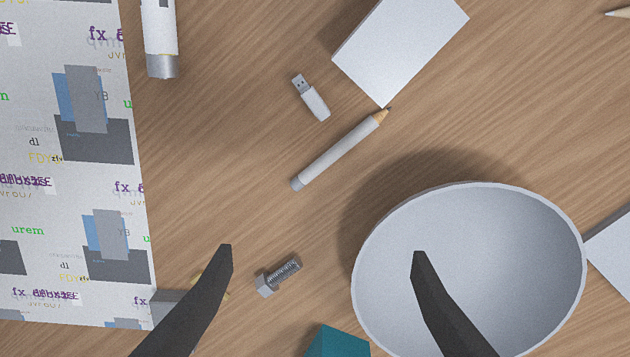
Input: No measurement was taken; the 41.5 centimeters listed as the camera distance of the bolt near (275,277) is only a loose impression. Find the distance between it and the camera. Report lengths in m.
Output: 0.302 meters
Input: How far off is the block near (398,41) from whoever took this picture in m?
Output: 0.187 meters
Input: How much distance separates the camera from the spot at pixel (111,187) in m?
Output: 0.294 meters
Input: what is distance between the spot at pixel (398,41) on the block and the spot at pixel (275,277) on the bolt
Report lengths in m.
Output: 0.211 meters
